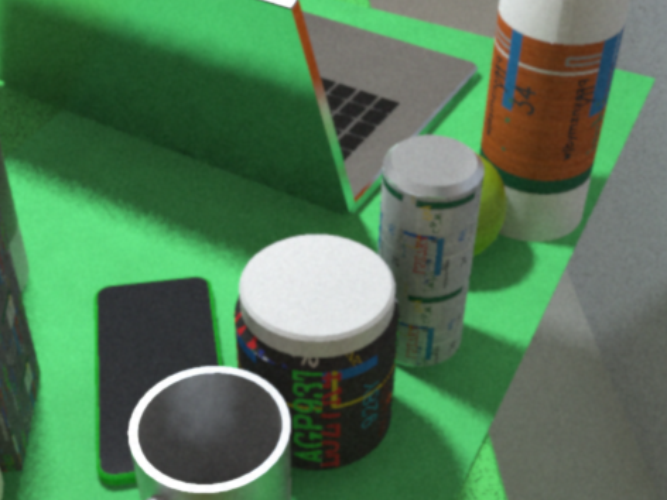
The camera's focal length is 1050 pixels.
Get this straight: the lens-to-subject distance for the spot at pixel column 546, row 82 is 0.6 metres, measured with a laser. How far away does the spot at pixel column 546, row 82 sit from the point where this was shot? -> 0.6 metres
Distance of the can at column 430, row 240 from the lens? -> 0.526 metres
